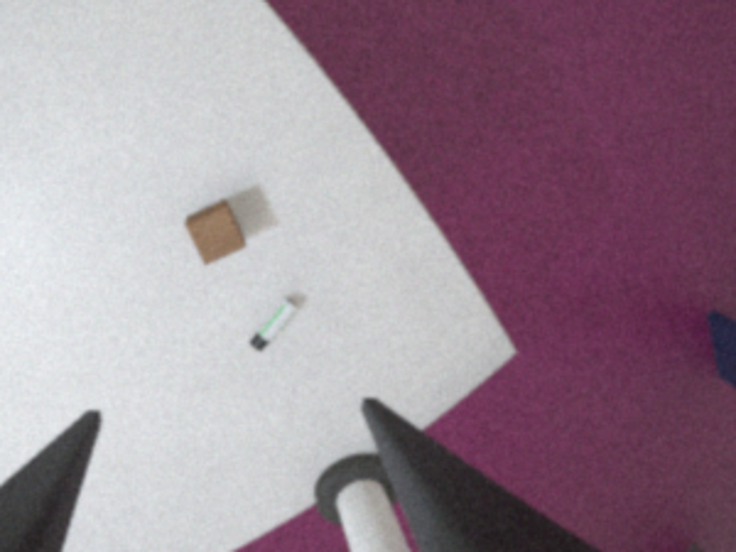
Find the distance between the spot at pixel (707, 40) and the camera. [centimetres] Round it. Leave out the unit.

128

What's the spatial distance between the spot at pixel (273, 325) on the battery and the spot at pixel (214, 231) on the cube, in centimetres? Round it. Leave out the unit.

10

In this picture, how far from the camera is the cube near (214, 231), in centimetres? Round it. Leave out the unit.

36

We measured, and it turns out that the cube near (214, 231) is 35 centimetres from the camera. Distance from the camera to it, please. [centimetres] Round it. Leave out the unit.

35

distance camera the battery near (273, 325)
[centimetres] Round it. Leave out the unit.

41

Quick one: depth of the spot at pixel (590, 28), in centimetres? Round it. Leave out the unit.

110

